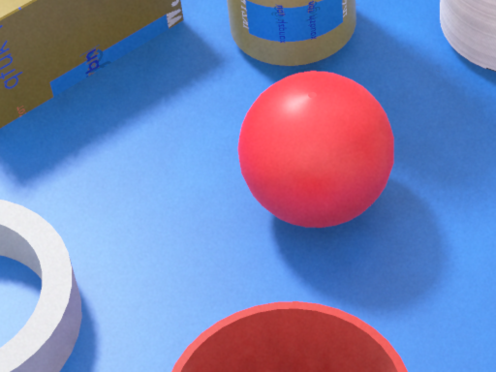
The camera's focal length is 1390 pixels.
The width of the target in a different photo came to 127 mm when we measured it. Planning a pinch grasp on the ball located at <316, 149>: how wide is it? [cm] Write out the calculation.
Distance ~ 58.1 cm
Endpoints: (238, 149), (393, 149)
Span in the image = 393 - 238 = 155 px
True span = distance * span in the image / focal length = 58.1 * 155 / 1390 = 6.5 cm
